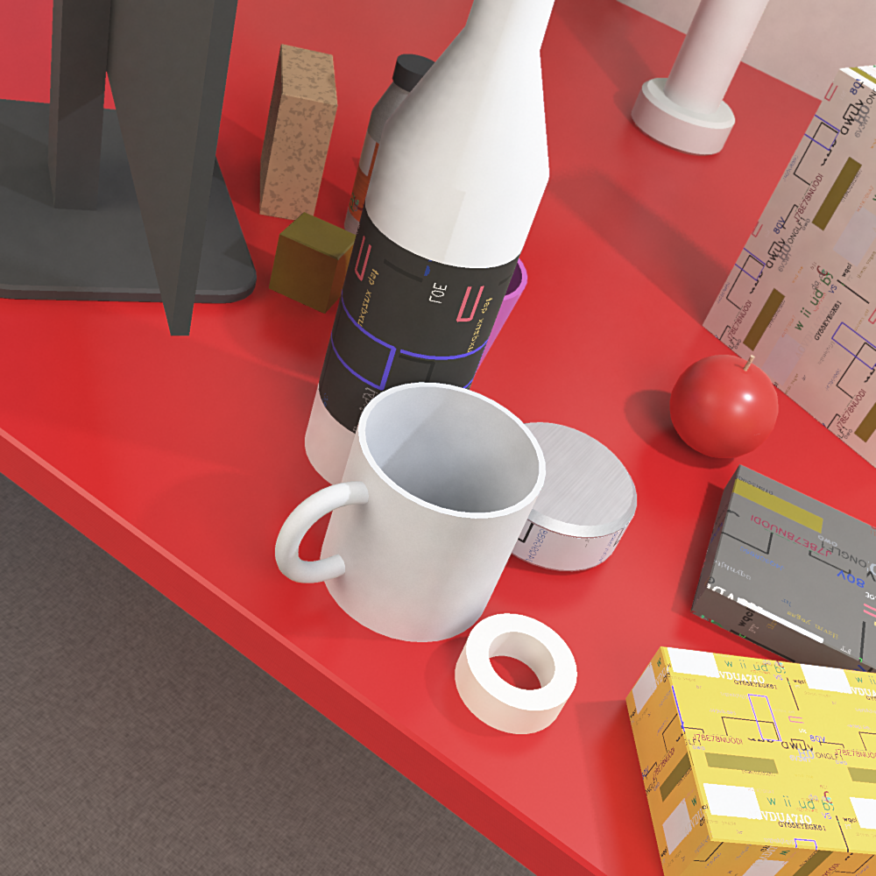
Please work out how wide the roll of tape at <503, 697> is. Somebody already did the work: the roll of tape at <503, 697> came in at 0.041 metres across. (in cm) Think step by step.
Real size = 4.1 cm, as given
No estimate is needed, so the answer is 4.1 cm.
